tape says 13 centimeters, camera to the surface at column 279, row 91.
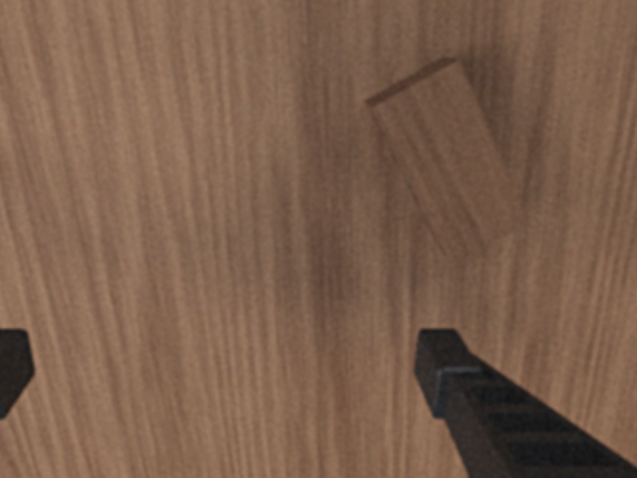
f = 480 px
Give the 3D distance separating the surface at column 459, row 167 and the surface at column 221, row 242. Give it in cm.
7.2 centimeters
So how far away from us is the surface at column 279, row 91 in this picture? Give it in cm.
13 centimeters
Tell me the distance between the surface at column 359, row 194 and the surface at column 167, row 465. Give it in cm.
12.7 centimeters
